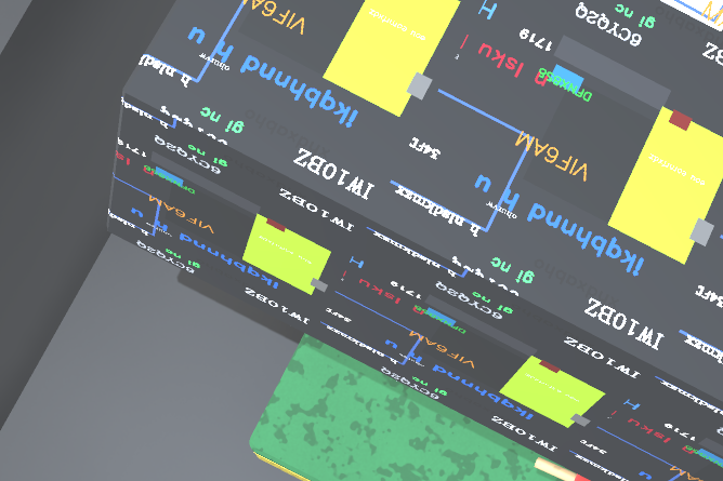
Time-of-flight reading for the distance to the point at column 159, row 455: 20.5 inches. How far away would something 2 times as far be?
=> 41 inches
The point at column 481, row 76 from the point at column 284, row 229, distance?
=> about 1.8 inches
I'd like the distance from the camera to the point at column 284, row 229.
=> about 13.5 inches
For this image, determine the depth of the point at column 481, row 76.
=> about 13.1 inches
